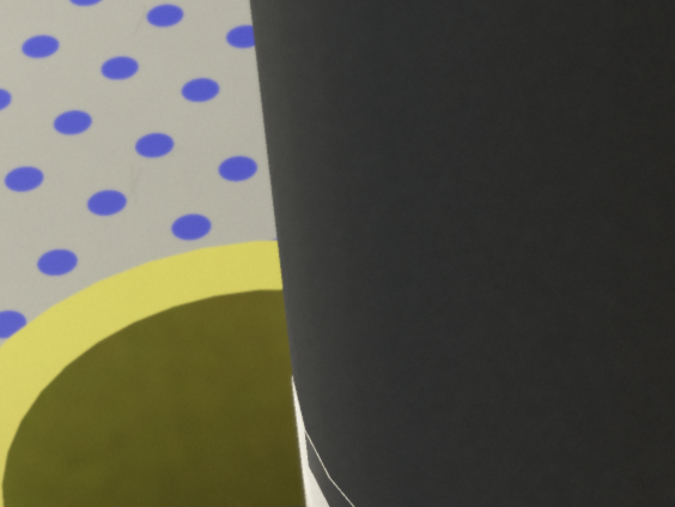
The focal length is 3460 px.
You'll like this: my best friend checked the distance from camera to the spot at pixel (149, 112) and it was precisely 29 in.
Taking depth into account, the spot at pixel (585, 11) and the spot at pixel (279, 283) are 11.5 in apart.
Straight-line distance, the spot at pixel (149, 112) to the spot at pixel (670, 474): 15.2 in.
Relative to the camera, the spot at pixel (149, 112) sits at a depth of 29 in.
